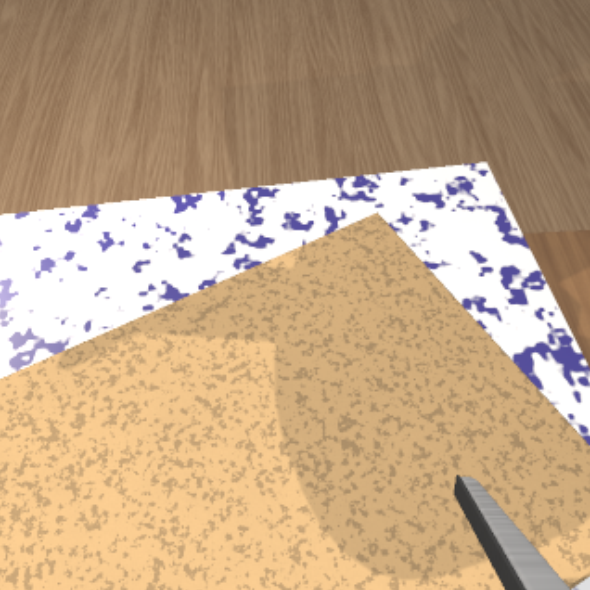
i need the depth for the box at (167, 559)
13.1 centimeters.
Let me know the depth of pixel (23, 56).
194 centimeters.
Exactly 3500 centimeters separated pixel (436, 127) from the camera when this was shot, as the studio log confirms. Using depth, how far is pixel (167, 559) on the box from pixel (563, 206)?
160.3 centimeters.
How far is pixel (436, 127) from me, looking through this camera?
That 3500 centimeters doesn't fit this picture. I'd estimate 171.9 centimeters.
